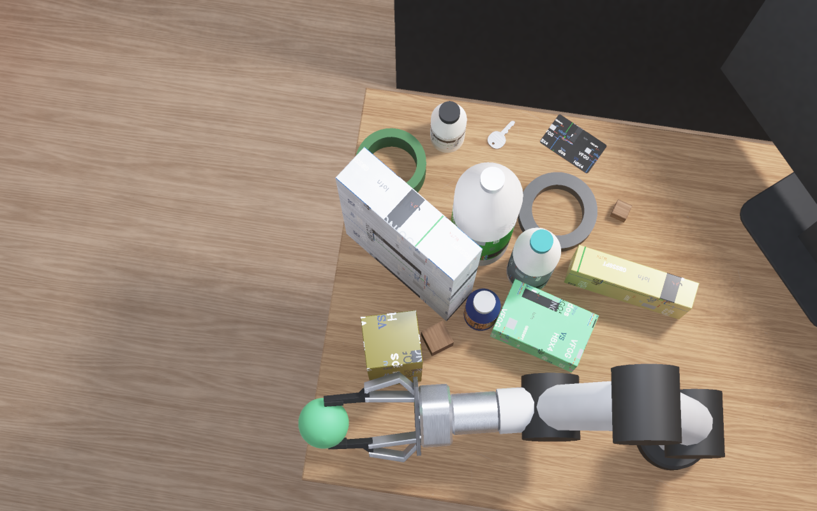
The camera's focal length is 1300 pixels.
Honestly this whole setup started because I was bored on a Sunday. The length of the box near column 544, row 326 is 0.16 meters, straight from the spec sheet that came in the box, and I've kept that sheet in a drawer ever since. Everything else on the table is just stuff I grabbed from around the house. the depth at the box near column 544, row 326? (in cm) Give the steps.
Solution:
Physical span = 16.0 cm (given)
Edges: (502, 307), (586, 344)
Span in the image = √((586 - 502)² + (344 - 307)²) = 92 px
Distance = focal length · physical span / span in the image = 1300 · 16.0 / 92 = 226.1 cm
